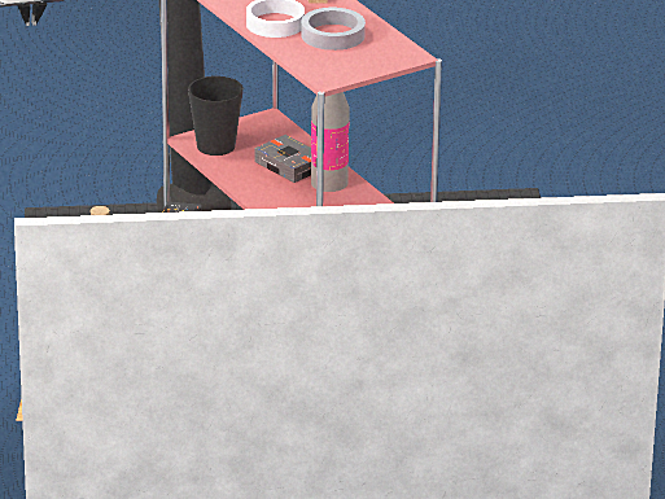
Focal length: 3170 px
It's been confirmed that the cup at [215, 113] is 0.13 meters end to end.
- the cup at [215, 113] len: 0.13 meters
